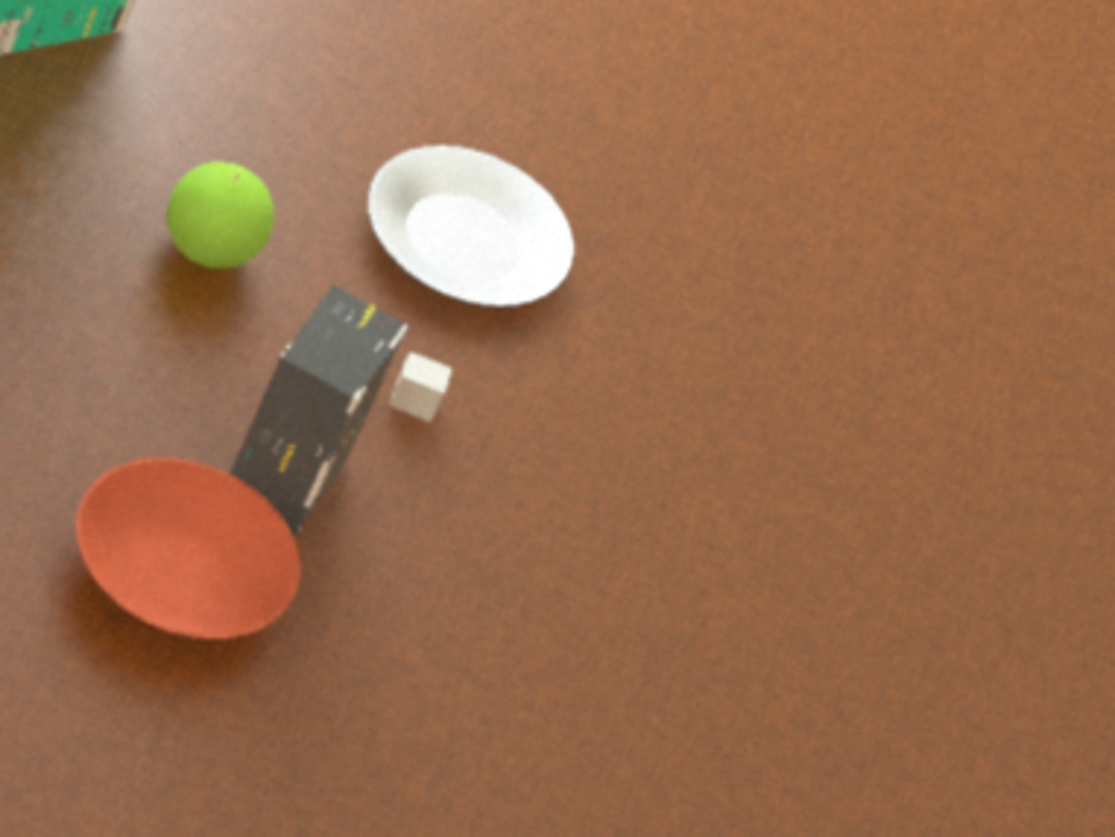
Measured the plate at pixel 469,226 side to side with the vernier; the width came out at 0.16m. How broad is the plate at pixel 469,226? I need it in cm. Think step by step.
True size ≈ 16.0 cm (your figure)
No estimate is needed, so the answer is 16.0 cm.
